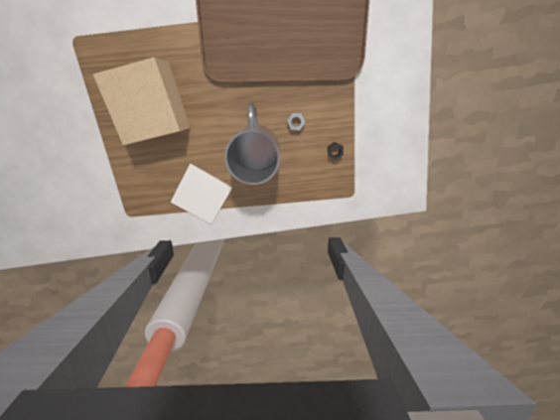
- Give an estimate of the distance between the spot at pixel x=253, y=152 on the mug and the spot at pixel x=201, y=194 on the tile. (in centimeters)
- 12.7 cm
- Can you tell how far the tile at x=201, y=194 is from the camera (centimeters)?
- 51.8 cm
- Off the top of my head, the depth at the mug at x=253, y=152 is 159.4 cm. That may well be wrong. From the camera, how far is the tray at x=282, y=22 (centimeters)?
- 41.9 cm
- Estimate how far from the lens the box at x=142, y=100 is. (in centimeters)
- 40.9 cm
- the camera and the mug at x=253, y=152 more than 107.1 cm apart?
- No
